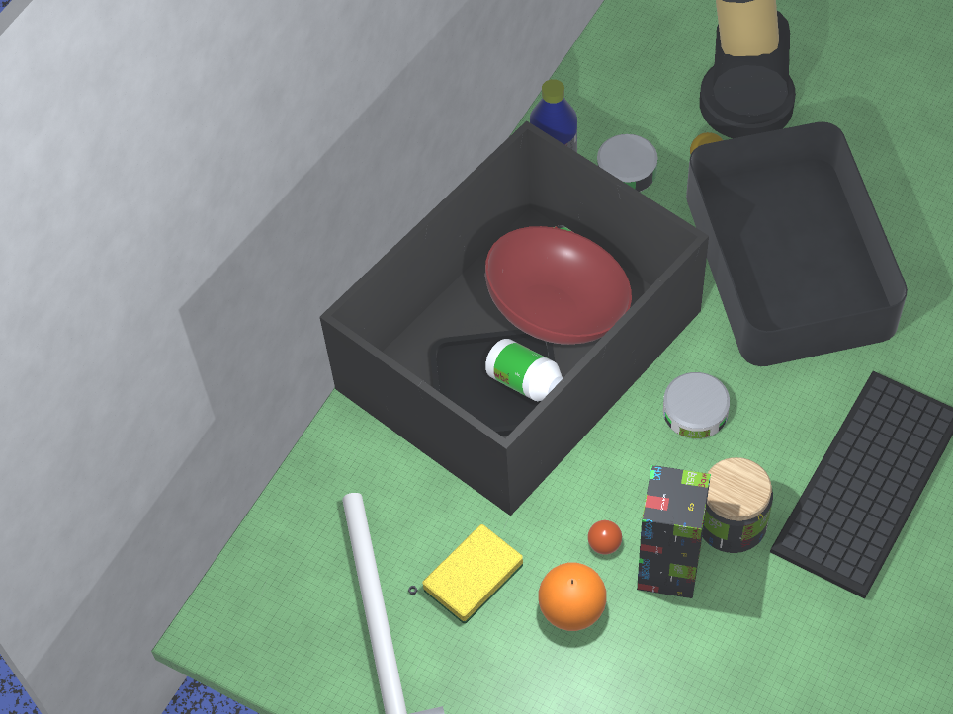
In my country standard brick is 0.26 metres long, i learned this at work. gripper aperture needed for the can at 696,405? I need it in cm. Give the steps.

Distance from the camera ≈ 230.7 cm
Opposite edges: (663, 405), (729, 405)
Apparent size = 729 - 663 = 66 px
Focal length ≈ 1800 px
Actual size = distance from the camera * apparent size / focal length = 230.7 * 66 / 1800 = 8.5 cm
